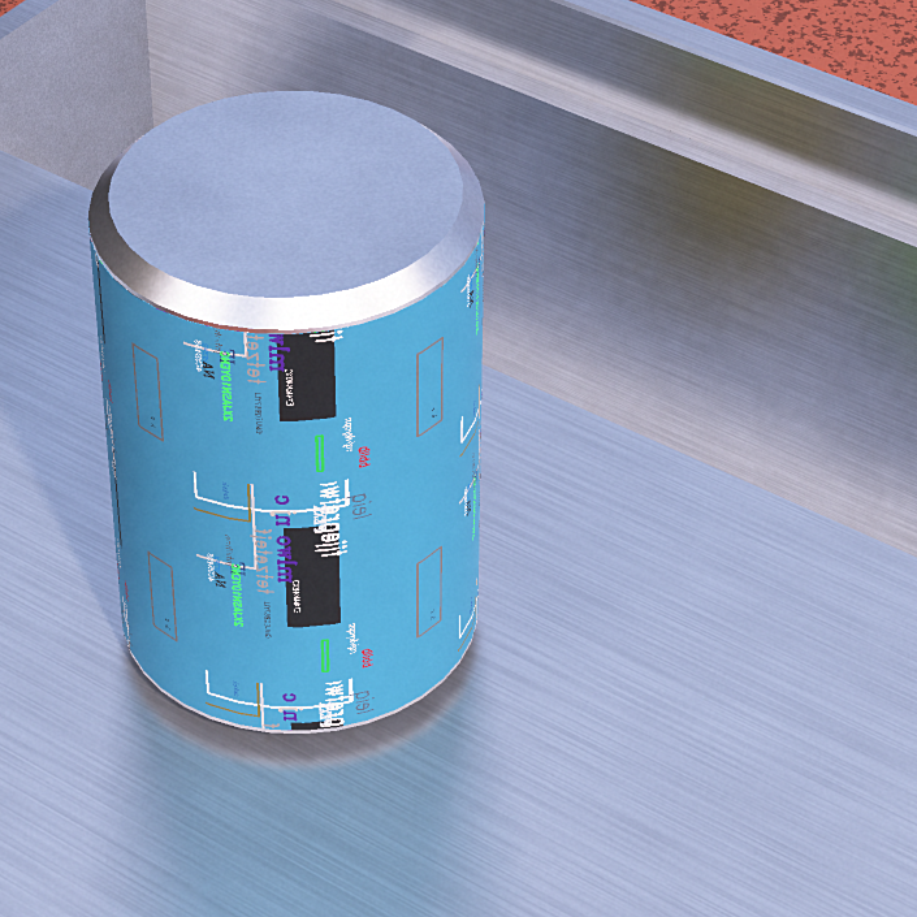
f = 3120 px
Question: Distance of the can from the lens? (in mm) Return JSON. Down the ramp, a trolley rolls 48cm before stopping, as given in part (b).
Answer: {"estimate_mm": 565}

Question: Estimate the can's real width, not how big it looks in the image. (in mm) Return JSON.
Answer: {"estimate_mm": 72}

